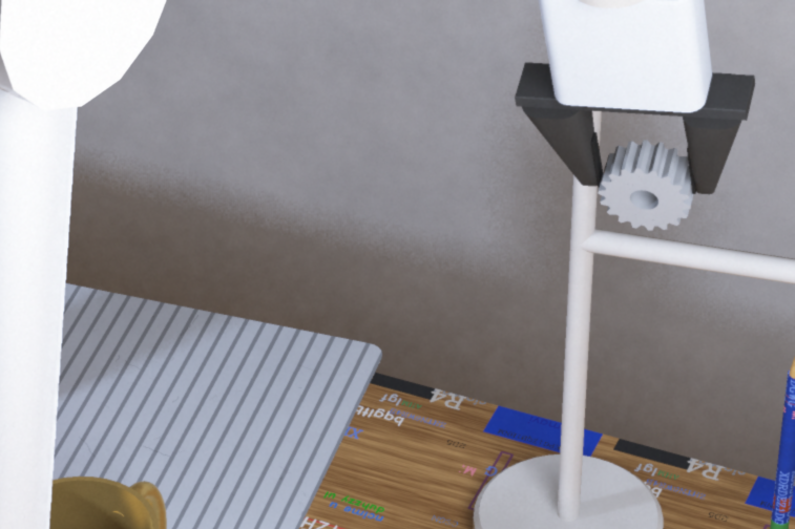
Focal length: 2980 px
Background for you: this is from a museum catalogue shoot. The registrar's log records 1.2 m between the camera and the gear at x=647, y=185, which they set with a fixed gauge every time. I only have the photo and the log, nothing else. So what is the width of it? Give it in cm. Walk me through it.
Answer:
Depth ≈ 120.0 cm (from the question)
Endpoints: (603, 173), (692, 197)
Apparent size = √((692 - 603)² + (197 - 173)²) = 92 px
Real size = depth × apparent size / focal length = 120.0 × 92 / 2980 = 3.7 cm
